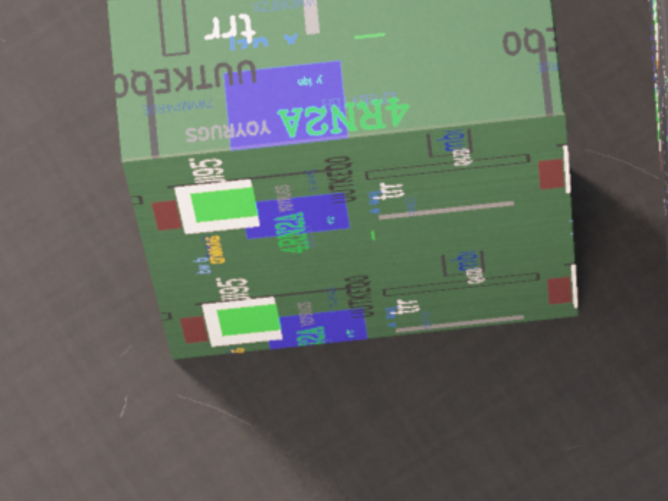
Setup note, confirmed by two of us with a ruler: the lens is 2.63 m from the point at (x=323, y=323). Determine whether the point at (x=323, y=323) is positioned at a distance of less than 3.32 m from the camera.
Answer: yes
